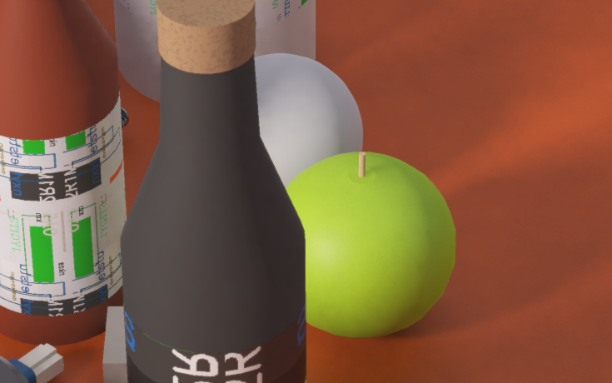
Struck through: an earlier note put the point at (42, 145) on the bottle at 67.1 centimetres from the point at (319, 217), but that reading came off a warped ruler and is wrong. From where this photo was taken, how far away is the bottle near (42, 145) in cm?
100.9 centimetres

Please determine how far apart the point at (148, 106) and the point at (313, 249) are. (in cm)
18.5 centimetres

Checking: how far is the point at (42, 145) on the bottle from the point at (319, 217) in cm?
10.7 centimetres

